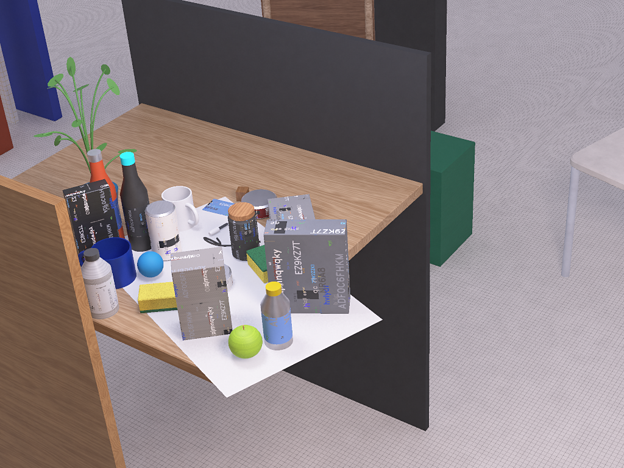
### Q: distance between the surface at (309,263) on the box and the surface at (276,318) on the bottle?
About 0.4 ft apart.

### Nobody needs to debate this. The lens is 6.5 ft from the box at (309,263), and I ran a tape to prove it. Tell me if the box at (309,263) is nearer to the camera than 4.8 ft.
no

